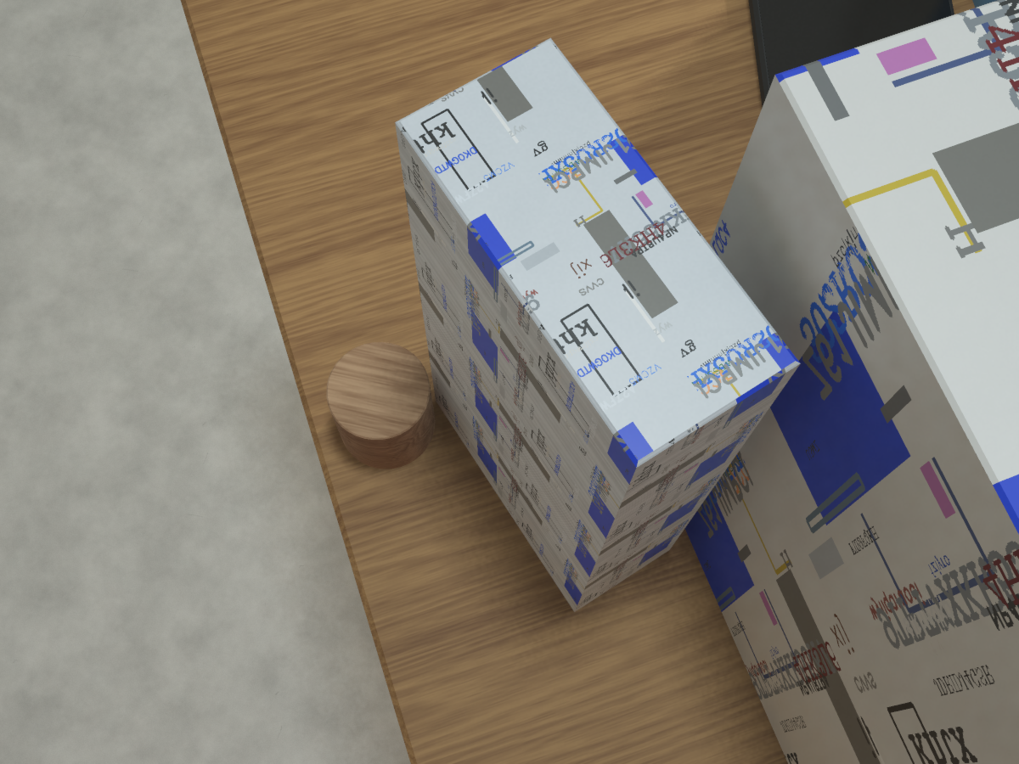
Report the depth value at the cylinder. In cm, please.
37.2
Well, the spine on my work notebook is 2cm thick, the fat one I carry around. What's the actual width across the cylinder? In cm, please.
3.1
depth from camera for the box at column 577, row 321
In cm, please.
22.7
